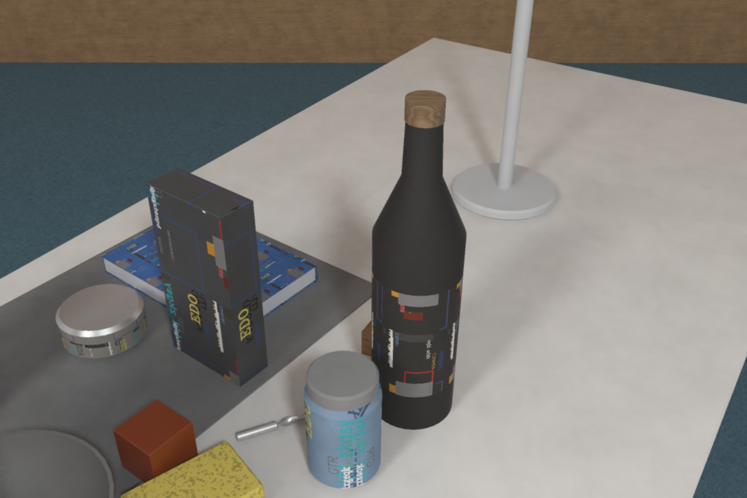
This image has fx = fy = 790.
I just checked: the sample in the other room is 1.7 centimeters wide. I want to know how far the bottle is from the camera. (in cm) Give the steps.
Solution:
Actual size ≈ 7.3 cm
Endpoints: (371, 258), (464, 261)
Apparent size = √((464 - 371)² + (261 - 258)²) = 93 px
Depth = focal length · actual size / apparent size = 790 · 7.3 / 93 = 62.0 cm
